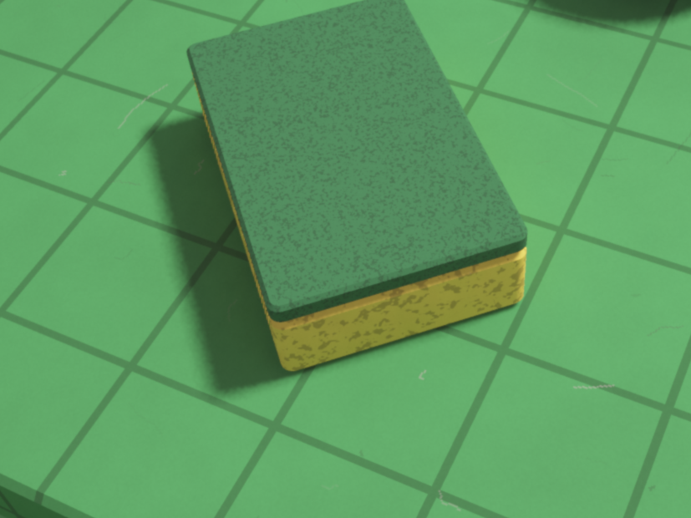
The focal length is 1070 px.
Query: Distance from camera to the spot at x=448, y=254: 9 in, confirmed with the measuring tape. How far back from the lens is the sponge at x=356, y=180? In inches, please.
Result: ~9.6 in.
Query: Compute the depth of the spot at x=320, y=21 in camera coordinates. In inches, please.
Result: ~11 in.
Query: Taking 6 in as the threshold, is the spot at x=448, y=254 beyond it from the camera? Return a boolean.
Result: True
